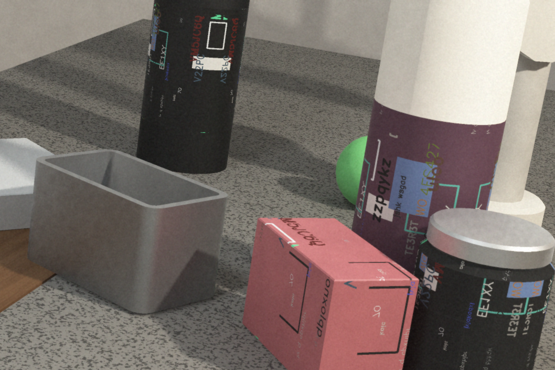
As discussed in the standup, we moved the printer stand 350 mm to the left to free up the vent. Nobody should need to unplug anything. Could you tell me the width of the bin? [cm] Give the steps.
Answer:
Distance ≈ 89.9 cm
Opposite edges: (31, 218), (220, 244)
Size in pixels = √((220 - 31)² + (244 - 218)²) = 191 px
Focal length ≈ 1290 px
True size = distance · size in pixels / focal length = 89.9 · 191 / 1290 = 13.3 cm
